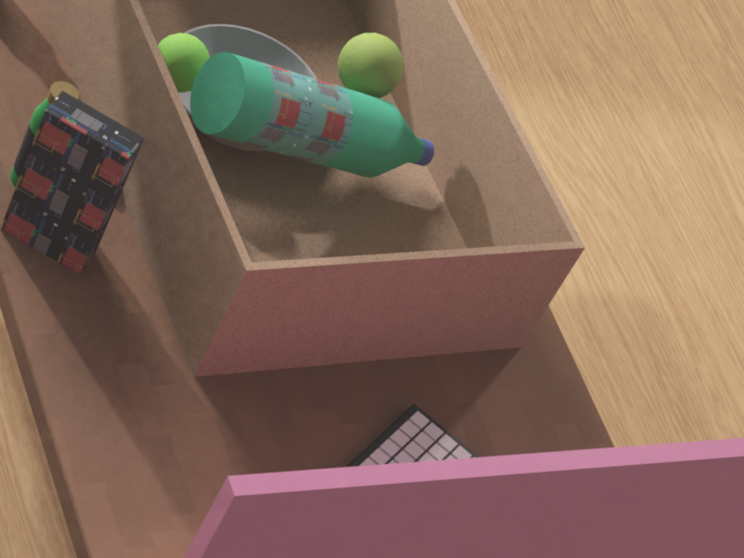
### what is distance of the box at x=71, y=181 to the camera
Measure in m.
2.48 meters

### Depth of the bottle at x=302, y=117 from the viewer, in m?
2.63 meters

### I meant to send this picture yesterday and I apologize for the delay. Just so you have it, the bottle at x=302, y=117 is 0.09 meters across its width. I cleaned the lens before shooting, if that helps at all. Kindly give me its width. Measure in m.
0.09 meters

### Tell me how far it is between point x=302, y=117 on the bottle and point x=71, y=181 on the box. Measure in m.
0.29 meters

